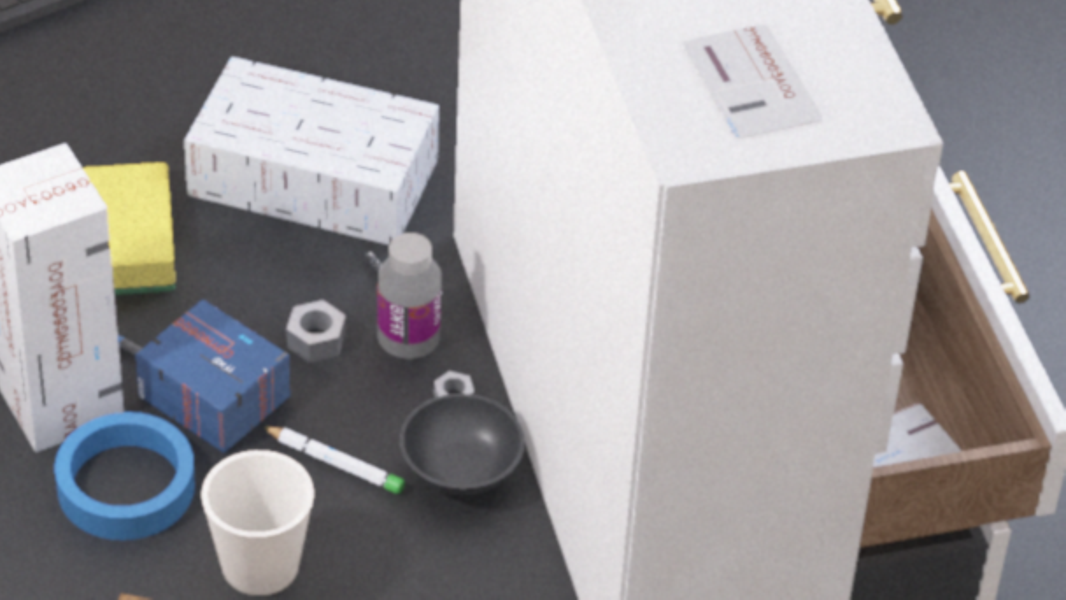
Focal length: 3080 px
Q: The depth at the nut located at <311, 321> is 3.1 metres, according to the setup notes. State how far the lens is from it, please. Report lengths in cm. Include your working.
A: Distance ≈ 310.0 cm (your figure)
Answer: 310.0 cm
